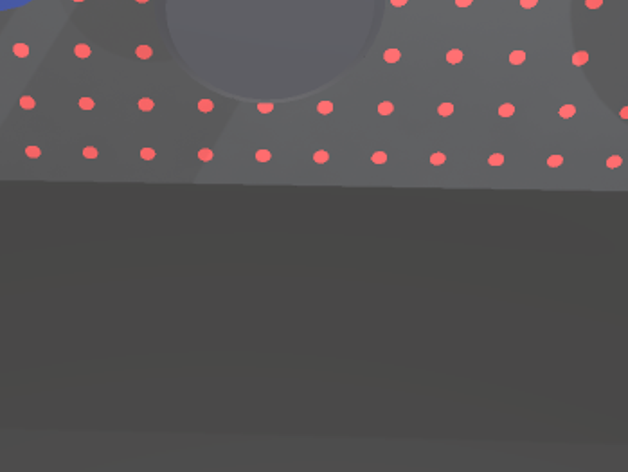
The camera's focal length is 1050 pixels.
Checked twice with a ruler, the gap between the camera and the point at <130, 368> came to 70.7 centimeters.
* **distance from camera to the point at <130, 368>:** 70.7 centimeters
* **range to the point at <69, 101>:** 37.3 centimeters
